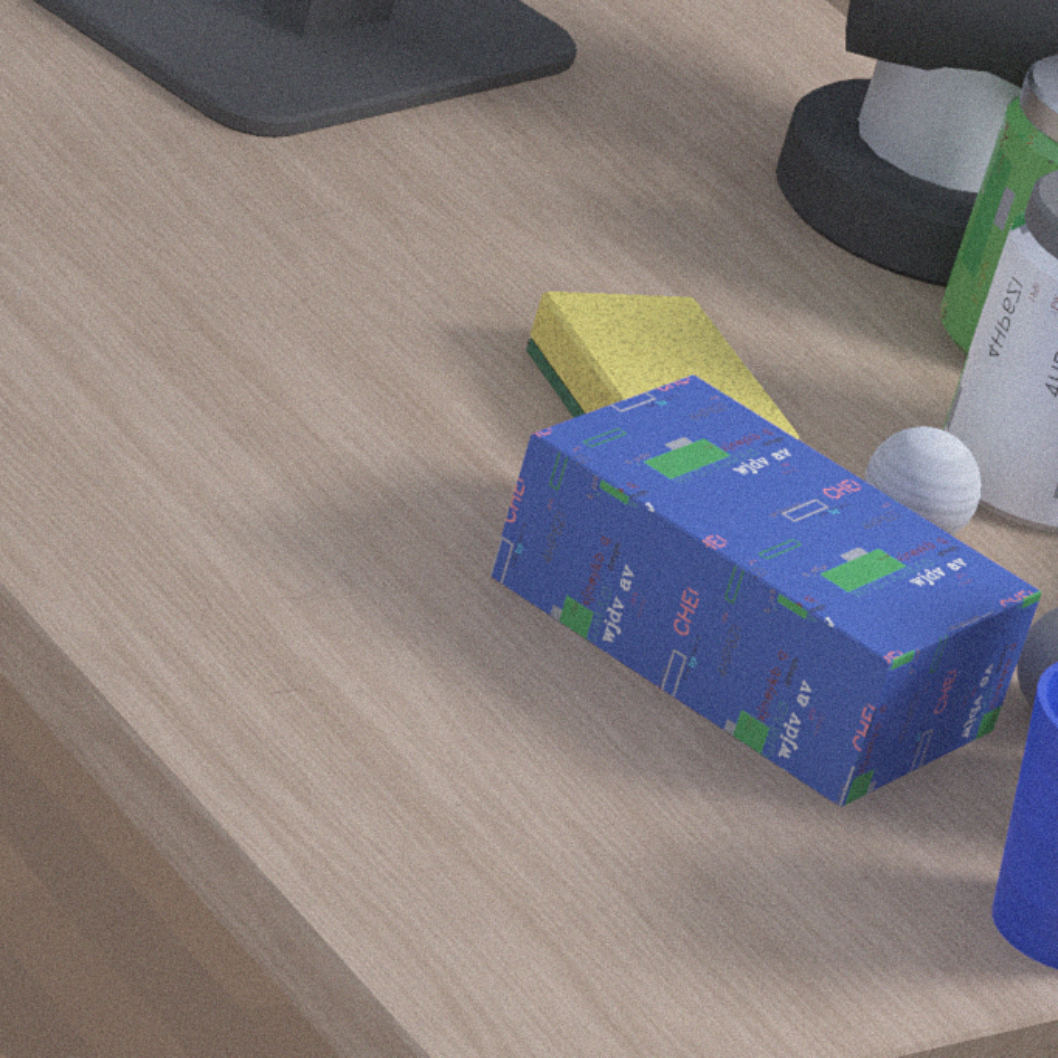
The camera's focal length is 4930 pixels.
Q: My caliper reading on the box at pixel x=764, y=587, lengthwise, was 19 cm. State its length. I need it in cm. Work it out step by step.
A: Actual size = 19.0 cm (from the question)
Answer: 19.0 cm
